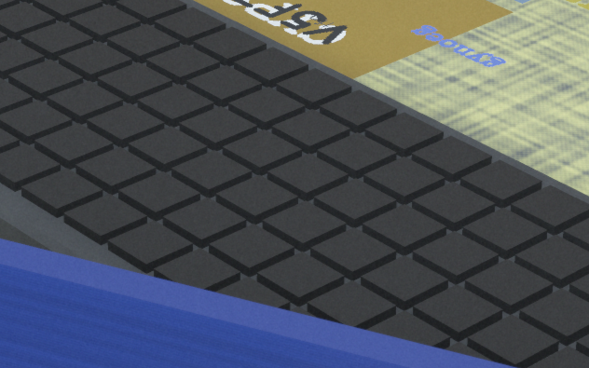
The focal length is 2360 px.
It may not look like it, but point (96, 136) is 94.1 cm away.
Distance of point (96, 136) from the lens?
The depth is 94.1 cm.
